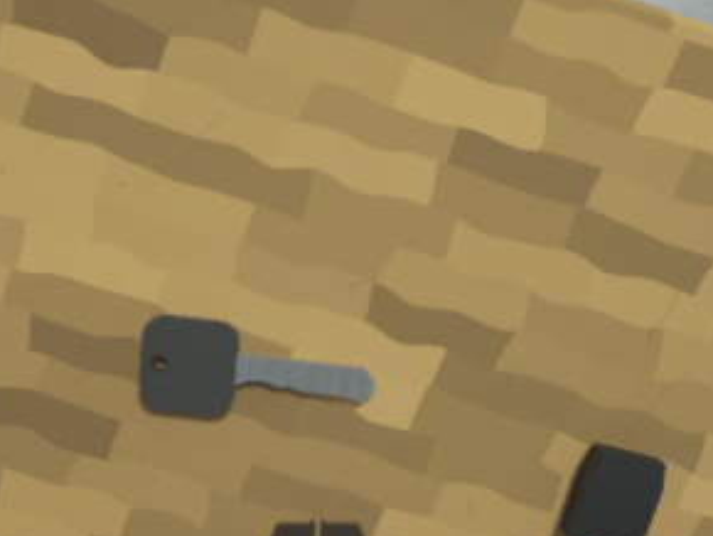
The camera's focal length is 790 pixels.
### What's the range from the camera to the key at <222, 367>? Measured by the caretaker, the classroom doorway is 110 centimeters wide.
It's roughly 17.6 centimeters from the lens.

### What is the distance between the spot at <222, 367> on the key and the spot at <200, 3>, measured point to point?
About 7.8 centimeters apart.

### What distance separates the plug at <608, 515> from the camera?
About 17.7 centimeters.

